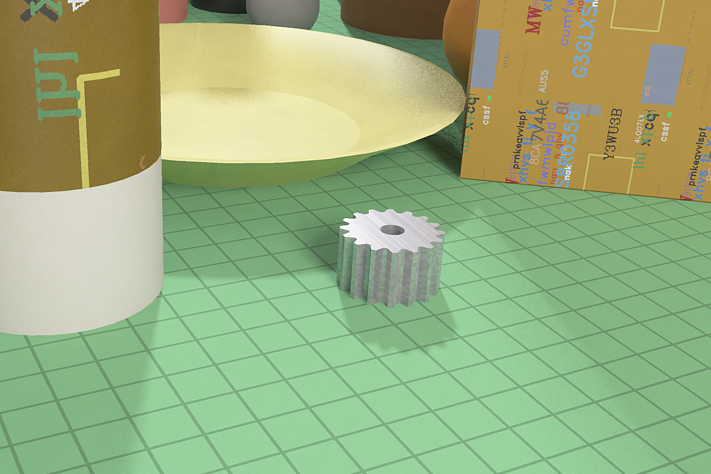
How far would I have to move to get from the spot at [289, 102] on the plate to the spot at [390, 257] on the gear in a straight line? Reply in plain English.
In the real scene, the spot at [289, 102] on the plate and the spot at [390, 257] on the gear are separated by 177 millimeters, point to point.

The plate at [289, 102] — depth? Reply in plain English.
The plate at [289, 102] sits 443 millimeters from the camera.

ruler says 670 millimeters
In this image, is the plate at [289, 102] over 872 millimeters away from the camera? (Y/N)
N

